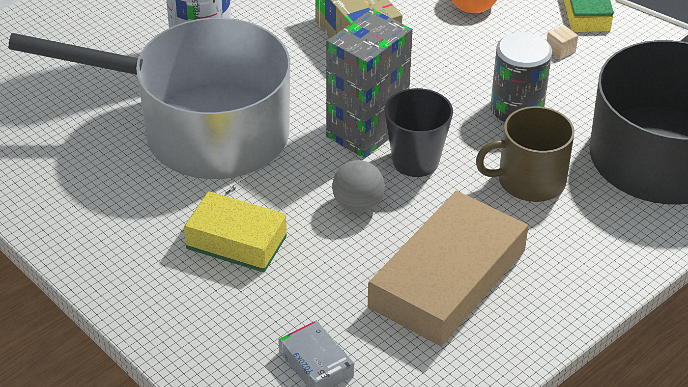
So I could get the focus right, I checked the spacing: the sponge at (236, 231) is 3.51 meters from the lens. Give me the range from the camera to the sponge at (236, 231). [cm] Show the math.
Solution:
Distance ≈ 351.0 cm (your figure)
So the depth is 351.0 cm.
